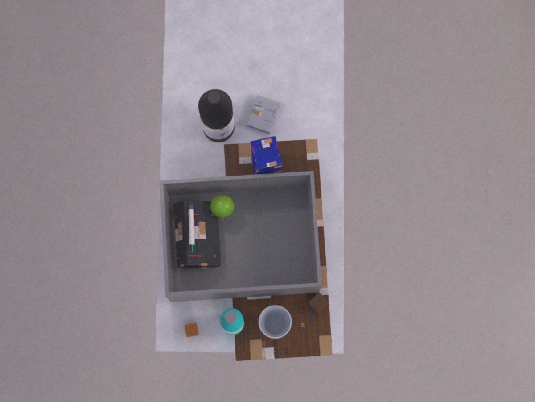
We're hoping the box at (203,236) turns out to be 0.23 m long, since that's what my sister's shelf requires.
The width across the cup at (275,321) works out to 0.09 m.
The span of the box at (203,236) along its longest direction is 0.18 m.
